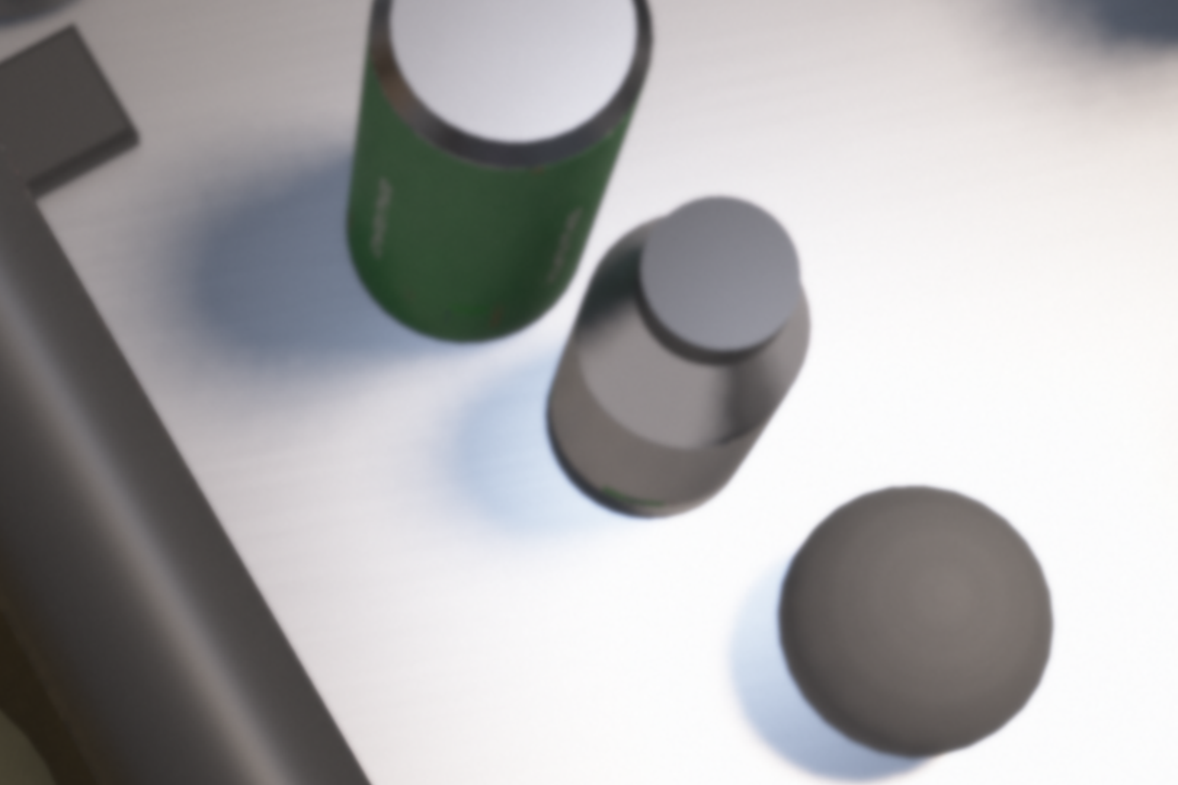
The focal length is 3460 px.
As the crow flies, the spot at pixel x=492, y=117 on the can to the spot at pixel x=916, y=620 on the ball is 14.2 cm.
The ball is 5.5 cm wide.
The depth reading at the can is 62.9 cm.
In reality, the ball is 5.5 cm wide.
